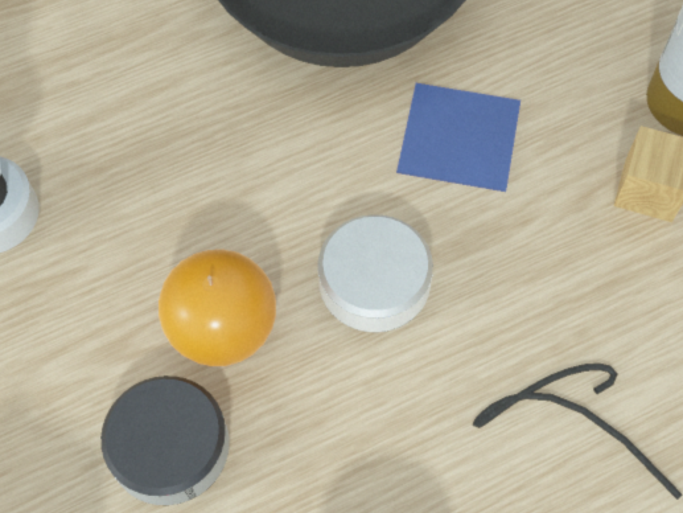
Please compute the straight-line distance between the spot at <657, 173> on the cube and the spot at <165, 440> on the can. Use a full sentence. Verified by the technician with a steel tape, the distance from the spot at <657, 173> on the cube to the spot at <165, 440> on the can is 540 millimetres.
As the crow flies, the spot at <657, 173> on the cube to the spot at <165, 440> on the can is 540 millimetres.

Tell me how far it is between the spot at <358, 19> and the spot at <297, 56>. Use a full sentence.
A straight line from the spot at <358, 19> to the spot at <297, 56> would be 101 millimetres long.

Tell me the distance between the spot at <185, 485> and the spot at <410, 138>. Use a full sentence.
The Euclidean distance from the spot at <185, 485> to the spot at <410, 138> measures 444 millimetres.

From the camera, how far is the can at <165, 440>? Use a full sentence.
Measured from the camera, the can at <165, 440> is 906 millimetres away.

